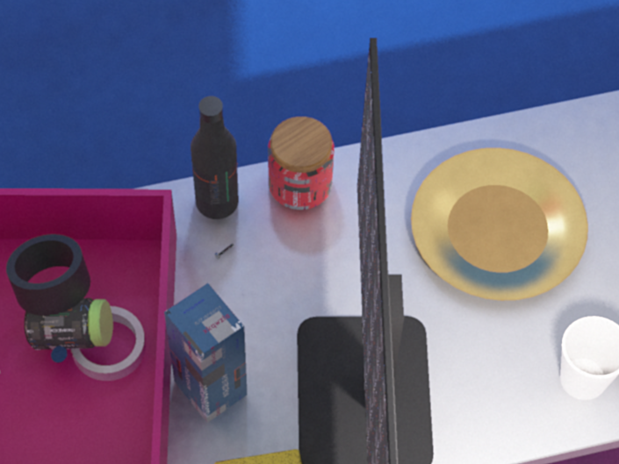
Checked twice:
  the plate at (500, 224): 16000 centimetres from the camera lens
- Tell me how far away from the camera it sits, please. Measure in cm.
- 16000 centimetres can't be right. It looks like about 211 centimetres.
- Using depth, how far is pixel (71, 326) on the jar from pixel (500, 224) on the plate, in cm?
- 60 centimetres
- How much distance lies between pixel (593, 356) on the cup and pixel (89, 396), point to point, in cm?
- 65 centimetres
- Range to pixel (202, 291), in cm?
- 183 centimetres
